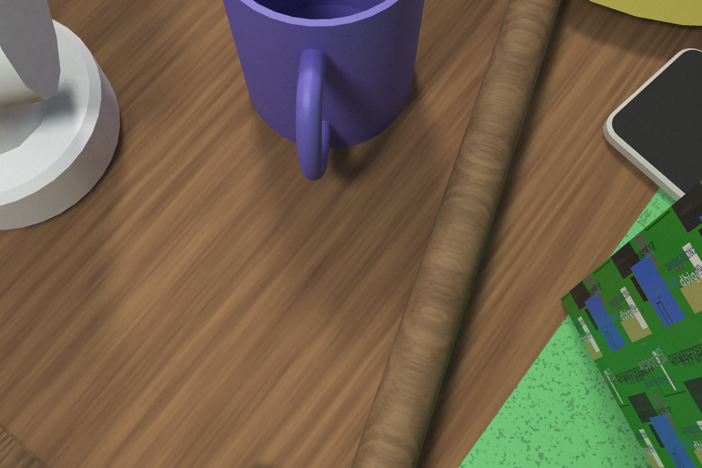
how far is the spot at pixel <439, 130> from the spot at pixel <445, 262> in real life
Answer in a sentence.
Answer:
That's roughly 3.2 in.
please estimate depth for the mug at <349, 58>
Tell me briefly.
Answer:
Around 10.7 in.
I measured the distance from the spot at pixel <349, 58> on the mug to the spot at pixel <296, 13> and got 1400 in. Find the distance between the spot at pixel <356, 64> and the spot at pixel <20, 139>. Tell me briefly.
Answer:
Just about 6 in.
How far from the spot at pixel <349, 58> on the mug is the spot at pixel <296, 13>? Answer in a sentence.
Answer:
1400 in can't be right. It looks like about 4.3 in.
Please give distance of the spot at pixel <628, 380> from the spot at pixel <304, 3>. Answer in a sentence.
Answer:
My estimate is 9.5 in.
